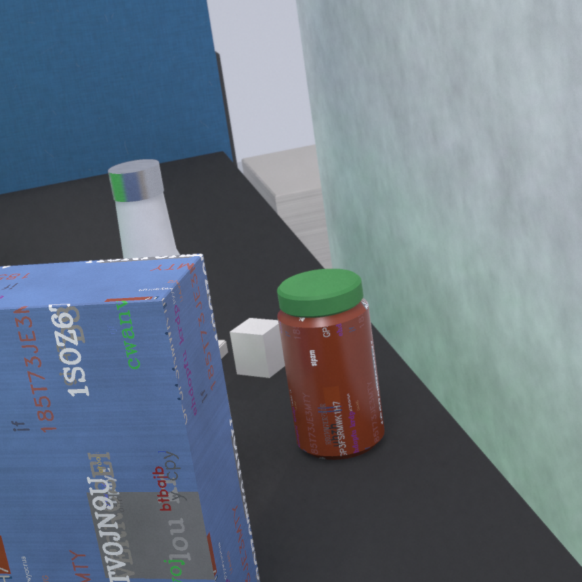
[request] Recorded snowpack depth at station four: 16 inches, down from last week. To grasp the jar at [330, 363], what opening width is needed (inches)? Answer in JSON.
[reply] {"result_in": 2.4}
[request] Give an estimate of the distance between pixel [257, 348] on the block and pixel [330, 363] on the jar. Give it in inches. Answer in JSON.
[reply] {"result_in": 7.2}
